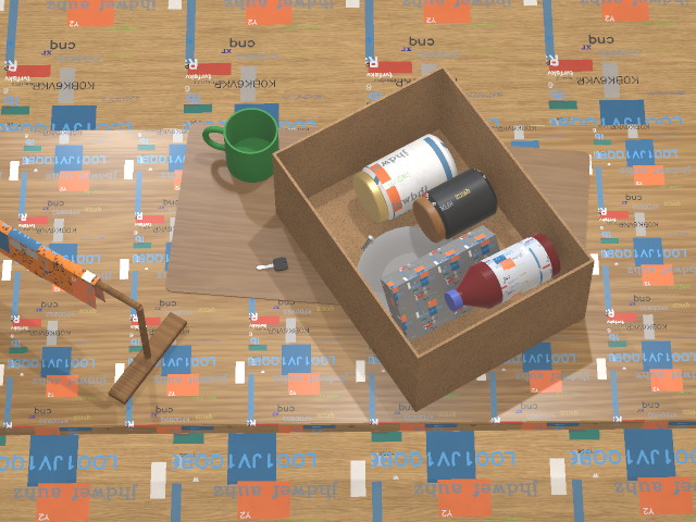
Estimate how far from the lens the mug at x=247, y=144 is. 3.66 meters
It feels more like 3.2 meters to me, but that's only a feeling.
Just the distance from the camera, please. 3.66 meters
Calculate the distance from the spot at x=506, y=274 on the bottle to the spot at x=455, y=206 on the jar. 0.16 meters
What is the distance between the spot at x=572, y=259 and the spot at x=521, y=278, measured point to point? 0.08 meters
